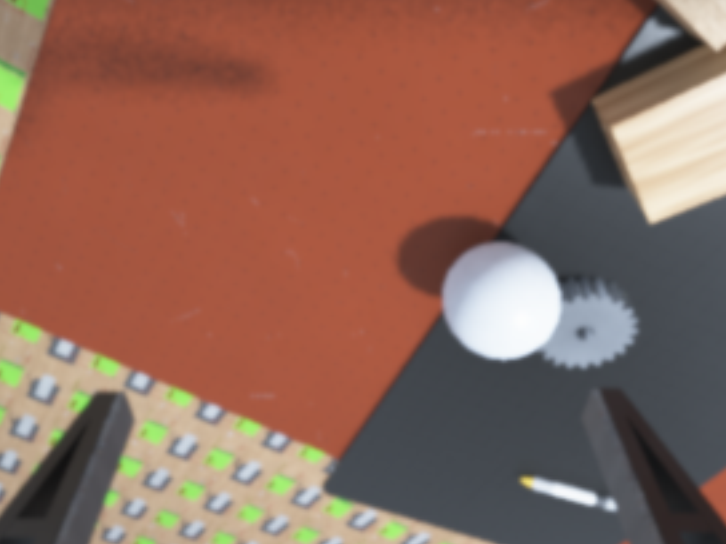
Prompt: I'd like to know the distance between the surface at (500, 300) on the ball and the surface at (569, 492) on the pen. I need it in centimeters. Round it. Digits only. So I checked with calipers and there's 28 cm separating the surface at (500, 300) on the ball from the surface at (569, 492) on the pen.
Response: 28

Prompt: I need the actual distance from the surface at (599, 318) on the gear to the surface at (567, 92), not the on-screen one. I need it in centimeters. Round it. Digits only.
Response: 15

